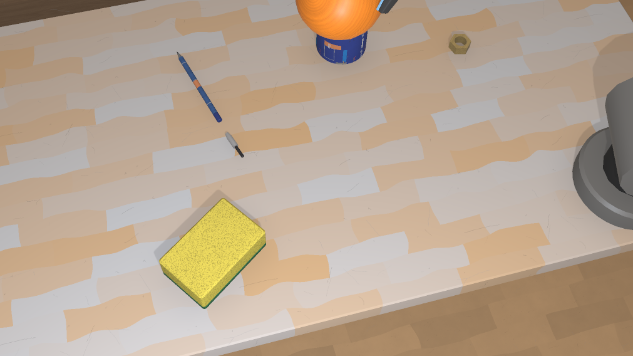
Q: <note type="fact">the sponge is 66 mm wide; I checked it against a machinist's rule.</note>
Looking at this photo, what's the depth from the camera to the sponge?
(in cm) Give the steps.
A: True size = 6.6 cm (your figure)
Opposite edges: (190, 229), (237, 274)
Apparent size = √((237 − 190)² + (274 − 229)²) = 65 px
Focal length ≈ 780 px
Distance from the camera = focal length × true size / apparent size = 780 × 6.6 / 65 = 79.2 cm
